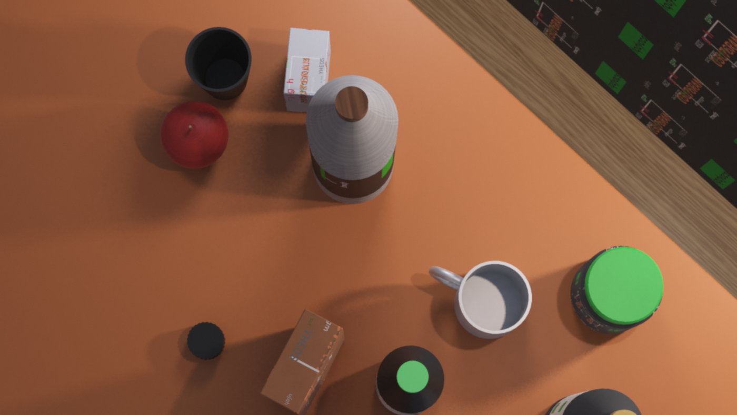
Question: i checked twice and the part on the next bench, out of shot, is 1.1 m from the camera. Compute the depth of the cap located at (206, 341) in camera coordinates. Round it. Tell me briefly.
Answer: About 1.7 m from the camera.

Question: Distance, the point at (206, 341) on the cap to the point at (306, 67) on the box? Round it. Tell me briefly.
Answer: They're about 0.3 m apart.

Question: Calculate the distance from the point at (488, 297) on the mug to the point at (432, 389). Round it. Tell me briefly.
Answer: Just about 0.2 m.

